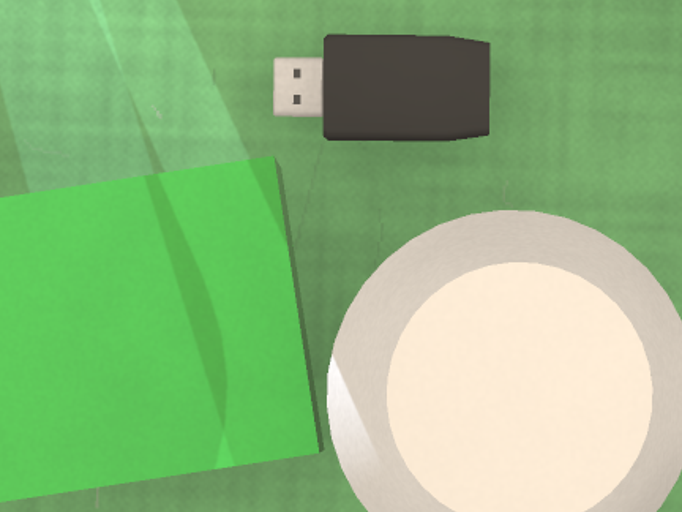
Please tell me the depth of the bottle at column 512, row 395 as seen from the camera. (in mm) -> The bottle at column 512, row 395 sits about 436 millimeters away.
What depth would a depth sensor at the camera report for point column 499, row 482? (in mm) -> Somewhere near 436 millimeters.
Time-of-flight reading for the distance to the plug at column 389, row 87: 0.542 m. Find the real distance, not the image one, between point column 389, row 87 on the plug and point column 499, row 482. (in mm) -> 117 millimeters
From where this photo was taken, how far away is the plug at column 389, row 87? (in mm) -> 542 millimeters.
